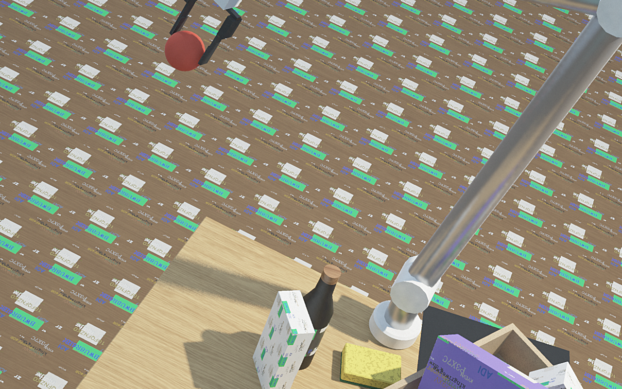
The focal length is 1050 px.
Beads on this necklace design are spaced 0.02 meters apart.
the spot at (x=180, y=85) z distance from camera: 3.8 meters
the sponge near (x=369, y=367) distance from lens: 1.9 meters
